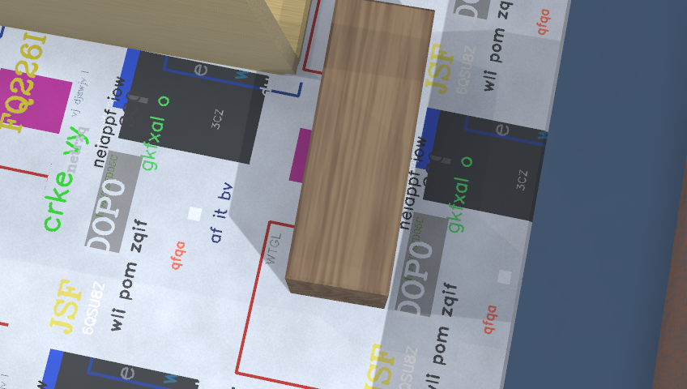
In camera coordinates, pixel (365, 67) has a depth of 520 mm.
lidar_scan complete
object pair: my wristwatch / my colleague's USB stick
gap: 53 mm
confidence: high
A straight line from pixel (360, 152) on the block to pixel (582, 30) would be 868 mm long.
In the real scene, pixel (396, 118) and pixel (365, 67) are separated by 28 mm, point to point.
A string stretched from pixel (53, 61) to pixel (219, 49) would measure 113 mm.
